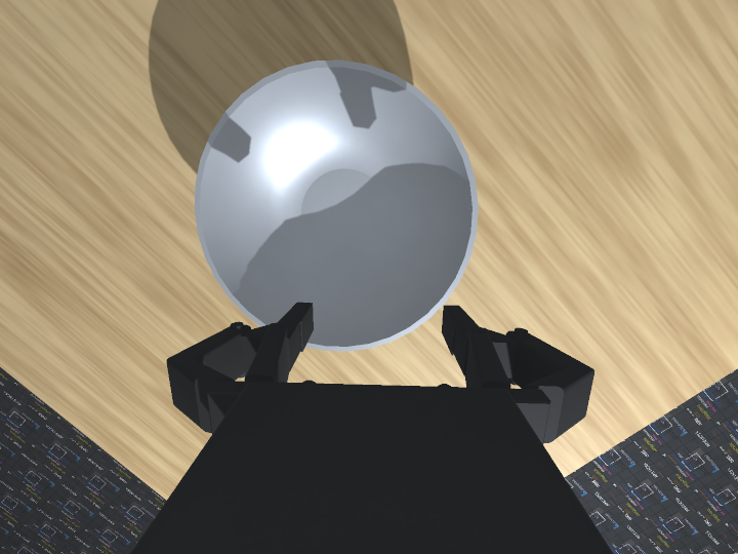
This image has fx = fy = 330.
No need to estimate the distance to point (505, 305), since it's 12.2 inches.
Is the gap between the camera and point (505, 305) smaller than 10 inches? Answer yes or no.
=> no
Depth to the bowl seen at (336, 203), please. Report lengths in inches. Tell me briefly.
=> 11.5 inches from the camera.
